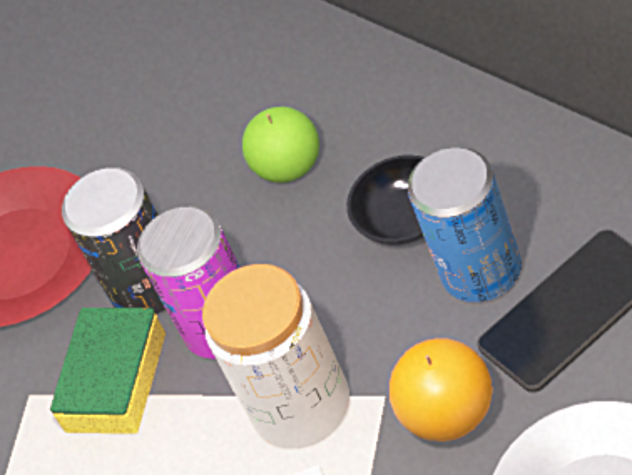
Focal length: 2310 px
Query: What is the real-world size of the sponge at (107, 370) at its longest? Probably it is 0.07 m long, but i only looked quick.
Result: 0.1 m
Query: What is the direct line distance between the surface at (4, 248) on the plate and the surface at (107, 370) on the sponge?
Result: 0.2 m
